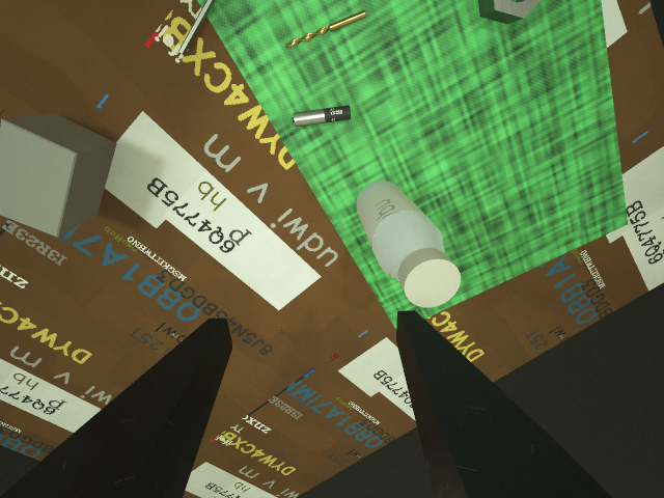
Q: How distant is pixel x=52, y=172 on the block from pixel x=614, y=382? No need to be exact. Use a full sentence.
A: Measured point to point, pixel x=52, y=172 on the block and pixel x=614, y=382 are 227 centimeters apart.
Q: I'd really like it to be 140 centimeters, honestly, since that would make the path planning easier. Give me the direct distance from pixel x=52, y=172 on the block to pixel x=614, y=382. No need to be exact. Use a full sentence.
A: As the crow flies, pixel x=52, y=172 on the block to pixel x=614, y=382 is 227 centimeters.
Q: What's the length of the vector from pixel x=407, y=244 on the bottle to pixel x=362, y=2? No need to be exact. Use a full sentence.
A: The straight-line distance between pixel x=407, y=244 on the bottle and pixel x=362, y=2 is 18 centimeters.
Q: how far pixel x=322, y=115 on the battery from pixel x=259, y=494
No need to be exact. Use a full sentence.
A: From pixel x=322, y=115 on the battery to pixel x=259, y=494 it is 54 centimeters.
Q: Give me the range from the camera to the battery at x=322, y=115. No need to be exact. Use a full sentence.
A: Relative to the camera, the battery at x=322, y=115 sits at a depth of 24 centimeters.
